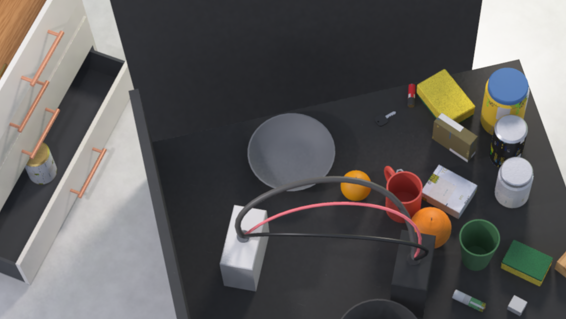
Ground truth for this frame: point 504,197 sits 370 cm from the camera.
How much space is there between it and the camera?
370 cm.
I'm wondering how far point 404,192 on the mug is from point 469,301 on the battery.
36 cm.
